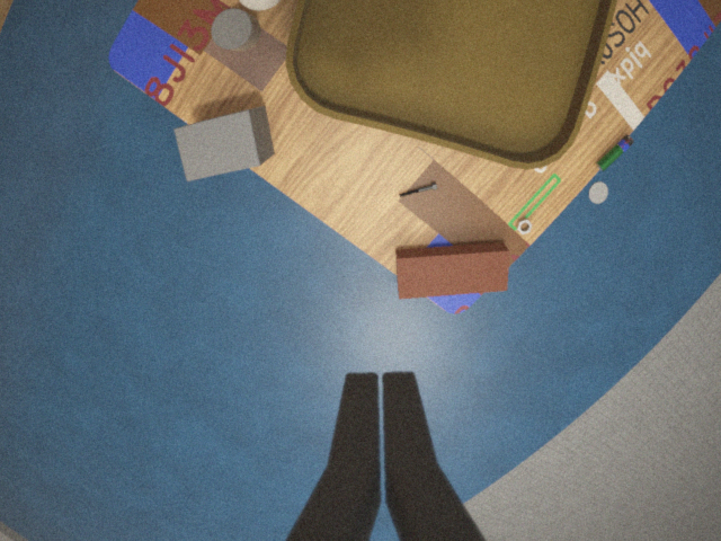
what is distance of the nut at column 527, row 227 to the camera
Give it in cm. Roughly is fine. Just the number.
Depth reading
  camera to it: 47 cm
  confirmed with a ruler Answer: 47
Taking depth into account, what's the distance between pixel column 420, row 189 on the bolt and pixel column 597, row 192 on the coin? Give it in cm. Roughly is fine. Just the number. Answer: 22
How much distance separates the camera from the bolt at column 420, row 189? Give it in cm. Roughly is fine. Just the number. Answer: 45
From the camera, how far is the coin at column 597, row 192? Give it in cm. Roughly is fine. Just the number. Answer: 45
